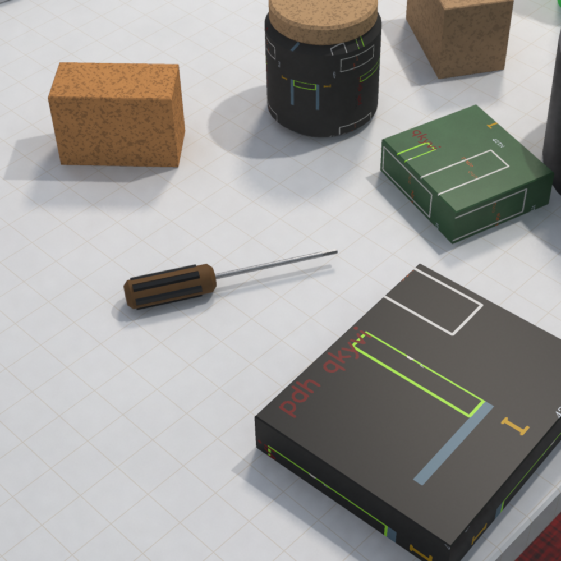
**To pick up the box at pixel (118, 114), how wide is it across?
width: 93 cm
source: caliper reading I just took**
It looks closer to 93mm, so I'd double-check that 93 cm.

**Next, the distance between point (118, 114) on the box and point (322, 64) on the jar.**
144mm

